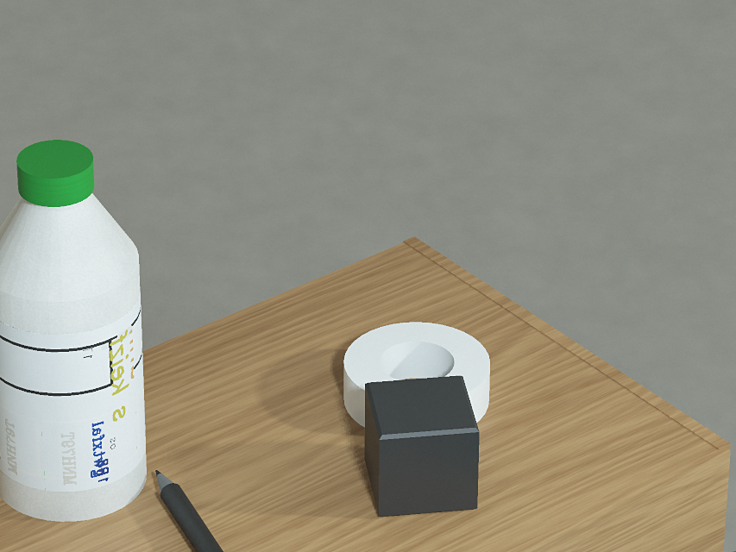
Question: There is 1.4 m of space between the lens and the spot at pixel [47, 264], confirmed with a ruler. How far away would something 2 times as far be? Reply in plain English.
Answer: It works out to 2.8 m.

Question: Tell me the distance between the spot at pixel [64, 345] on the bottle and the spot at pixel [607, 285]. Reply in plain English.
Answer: I get 2.5 m.

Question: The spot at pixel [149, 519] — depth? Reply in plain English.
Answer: 1.5 m from the camera.

